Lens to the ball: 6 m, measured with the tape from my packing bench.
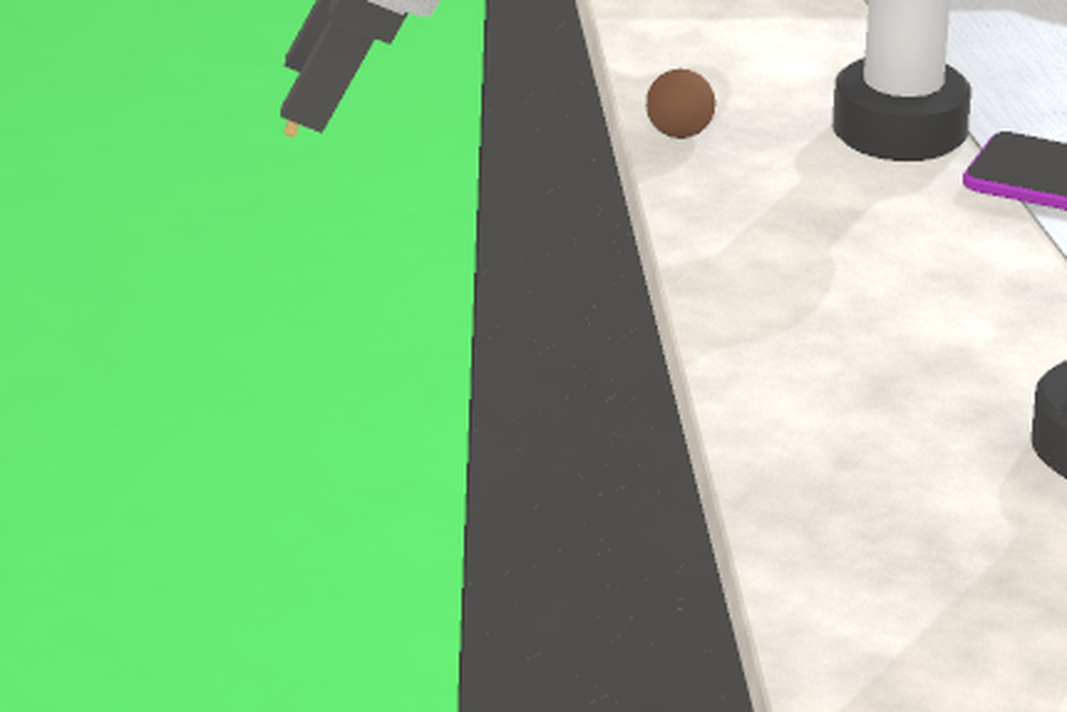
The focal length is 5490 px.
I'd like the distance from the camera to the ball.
6 m.

